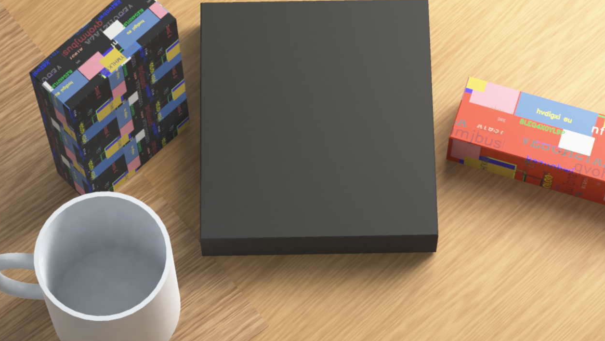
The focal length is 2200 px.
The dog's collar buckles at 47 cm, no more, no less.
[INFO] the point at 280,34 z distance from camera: 147 cm
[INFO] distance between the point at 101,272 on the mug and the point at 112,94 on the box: 15 cm
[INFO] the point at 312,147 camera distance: 144 cm
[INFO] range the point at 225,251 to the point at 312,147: 9 cm
